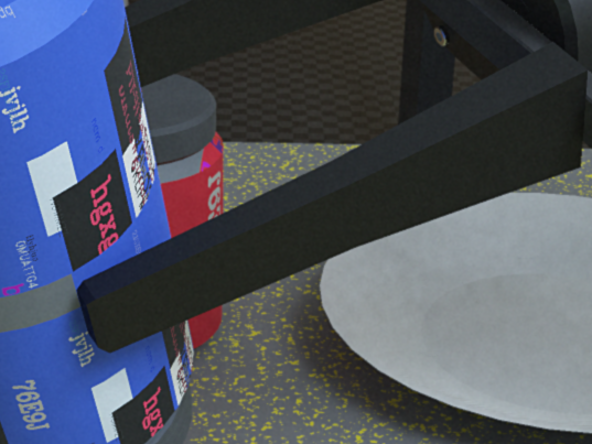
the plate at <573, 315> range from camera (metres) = 0.648
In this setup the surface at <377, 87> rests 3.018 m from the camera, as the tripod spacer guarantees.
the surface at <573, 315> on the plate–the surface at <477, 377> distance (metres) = 0.07
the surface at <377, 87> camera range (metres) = 3.018
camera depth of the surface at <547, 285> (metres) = 0.672
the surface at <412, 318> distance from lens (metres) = 0.638
